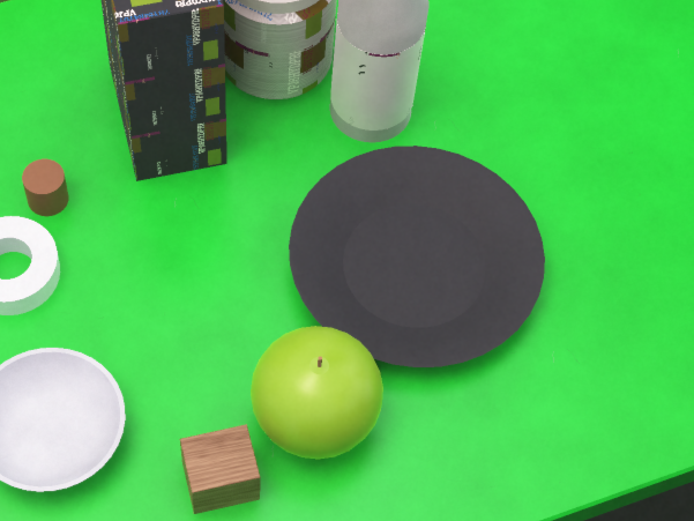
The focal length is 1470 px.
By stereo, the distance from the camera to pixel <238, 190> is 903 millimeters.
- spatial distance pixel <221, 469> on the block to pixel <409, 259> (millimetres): 185
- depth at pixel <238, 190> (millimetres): 903
